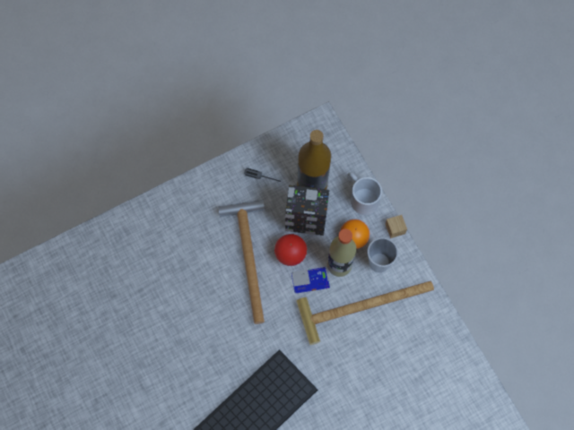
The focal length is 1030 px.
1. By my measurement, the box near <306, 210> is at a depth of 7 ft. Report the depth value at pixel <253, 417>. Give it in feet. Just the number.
6.9
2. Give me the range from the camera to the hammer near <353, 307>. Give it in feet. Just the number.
7.2
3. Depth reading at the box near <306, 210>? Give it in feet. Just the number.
7
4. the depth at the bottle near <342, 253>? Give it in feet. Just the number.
6.9
